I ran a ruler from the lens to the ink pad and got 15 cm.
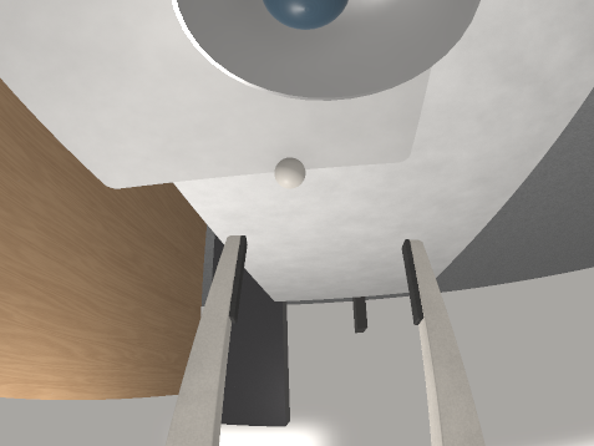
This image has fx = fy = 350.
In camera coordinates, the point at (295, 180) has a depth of 40 cm.
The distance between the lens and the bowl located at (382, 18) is 22 cm.
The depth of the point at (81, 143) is 37 cm.
